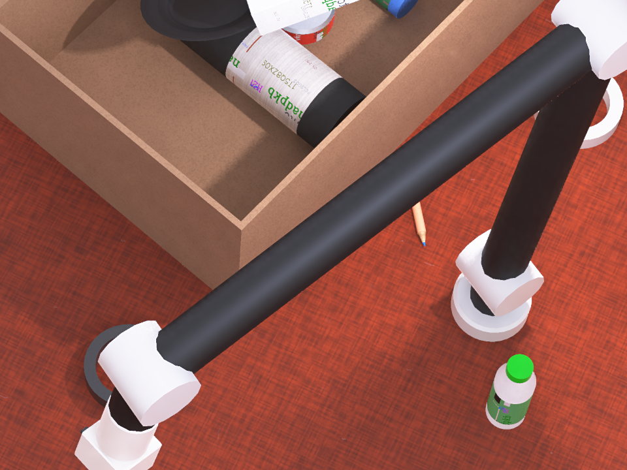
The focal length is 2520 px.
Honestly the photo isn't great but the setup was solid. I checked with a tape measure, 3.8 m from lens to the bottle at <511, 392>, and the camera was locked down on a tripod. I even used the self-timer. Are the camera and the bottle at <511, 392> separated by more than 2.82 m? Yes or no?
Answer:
yes
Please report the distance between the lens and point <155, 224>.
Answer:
approximately 3.97 m
